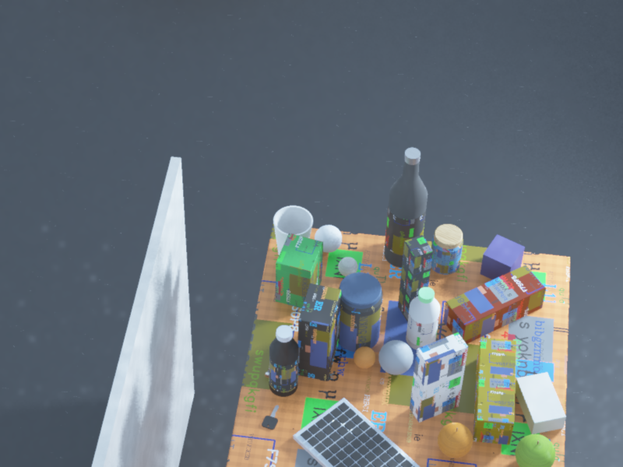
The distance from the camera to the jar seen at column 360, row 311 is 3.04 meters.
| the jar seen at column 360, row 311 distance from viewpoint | 3.04 meters. |
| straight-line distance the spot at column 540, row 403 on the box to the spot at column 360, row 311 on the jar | 0.38 meters. |
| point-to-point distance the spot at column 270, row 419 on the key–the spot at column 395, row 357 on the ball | 0.27 meters. |
